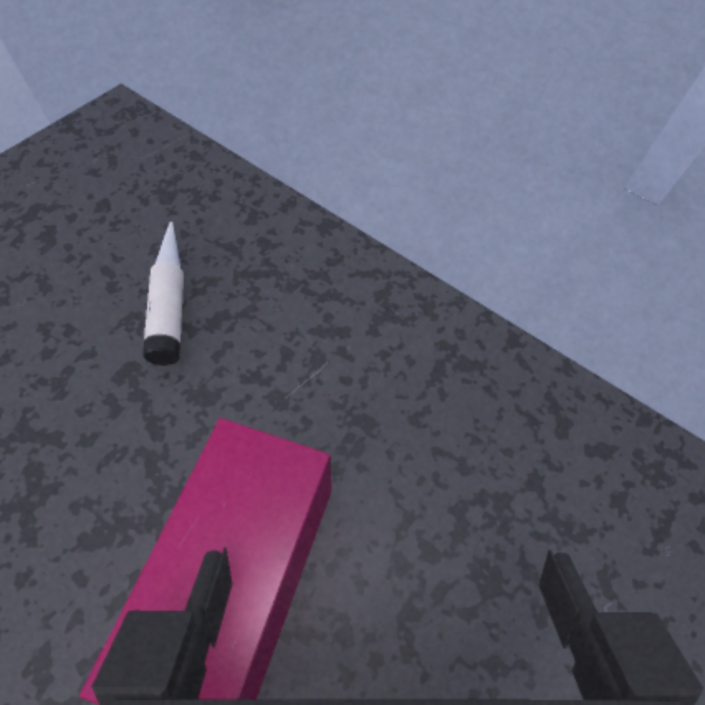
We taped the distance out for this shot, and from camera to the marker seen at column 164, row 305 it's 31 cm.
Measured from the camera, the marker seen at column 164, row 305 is 31 cm away.
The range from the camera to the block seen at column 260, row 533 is 19.3 cm.
